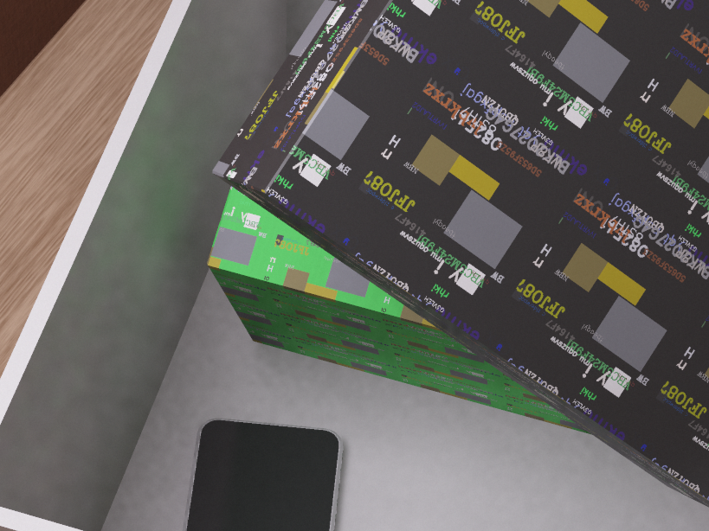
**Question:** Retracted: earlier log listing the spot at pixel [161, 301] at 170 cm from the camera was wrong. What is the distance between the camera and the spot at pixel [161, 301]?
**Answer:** 116.3 cm.

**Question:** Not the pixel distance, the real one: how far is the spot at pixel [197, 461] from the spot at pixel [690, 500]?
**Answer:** 23.1 cm.

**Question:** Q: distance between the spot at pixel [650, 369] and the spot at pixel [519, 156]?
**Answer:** 9.7 cm.

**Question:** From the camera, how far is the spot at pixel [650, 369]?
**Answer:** 93.3 cm.

